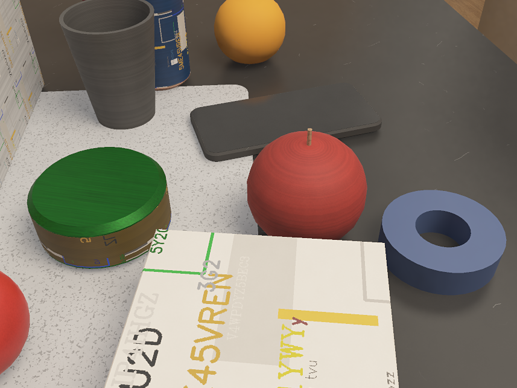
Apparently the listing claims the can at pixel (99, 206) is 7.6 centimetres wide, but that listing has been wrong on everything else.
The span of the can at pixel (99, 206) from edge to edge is 8 centimetres.
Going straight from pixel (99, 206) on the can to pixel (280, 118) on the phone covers 17.6 centimetres.
